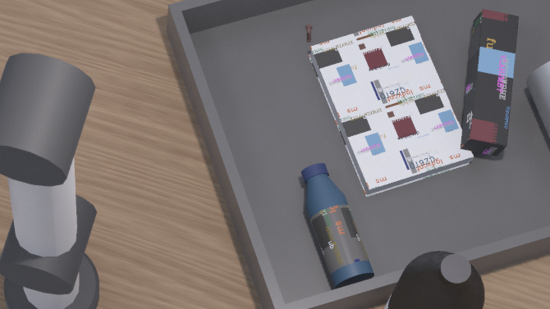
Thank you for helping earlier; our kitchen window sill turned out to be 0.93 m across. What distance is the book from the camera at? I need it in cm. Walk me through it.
True size ≈ 13.6 cm
Opposite edges: (337, 126), (441, 84)
Size in the image = √((441 − 337)² + (126 − 84)²) = 112 px
Focal length ≈ 1770 px
Depth = focal length × true size ÷ size in the image = 1770 × 13.6 ÷ 112 = 214.9 cm
